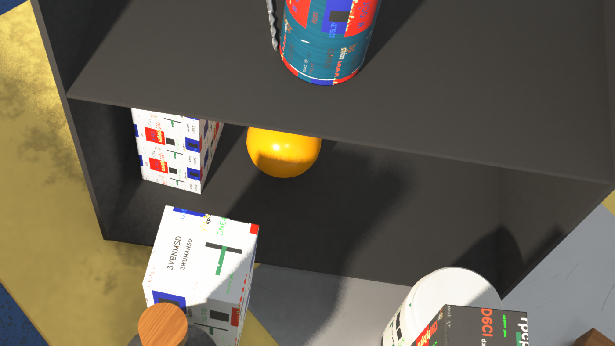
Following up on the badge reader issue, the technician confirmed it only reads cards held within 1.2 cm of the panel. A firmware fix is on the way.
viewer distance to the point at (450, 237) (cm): 87
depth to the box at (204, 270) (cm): 62.4
